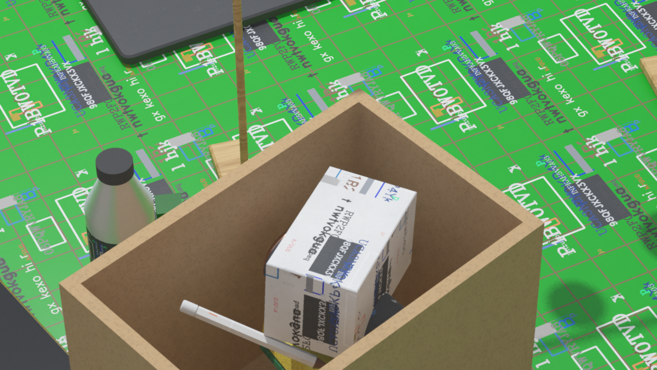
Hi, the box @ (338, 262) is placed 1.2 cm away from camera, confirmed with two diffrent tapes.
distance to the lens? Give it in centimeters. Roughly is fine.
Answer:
1.2 cm can't be right. It looks like about 166 cm.
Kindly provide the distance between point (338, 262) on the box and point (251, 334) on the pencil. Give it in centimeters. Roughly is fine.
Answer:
Approximately 9 cm.
